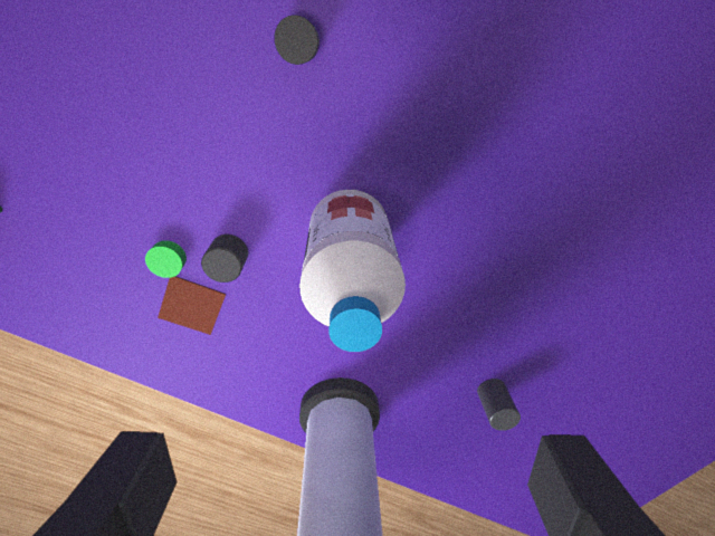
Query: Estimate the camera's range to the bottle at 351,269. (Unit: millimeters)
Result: 239 millimetres.
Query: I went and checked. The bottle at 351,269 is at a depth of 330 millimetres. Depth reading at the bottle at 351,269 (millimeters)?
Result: 330 millimetres.
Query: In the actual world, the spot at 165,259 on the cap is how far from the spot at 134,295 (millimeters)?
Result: 87 millimetres.
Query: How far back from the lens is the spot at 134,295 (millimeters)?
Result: 523 millimetres.
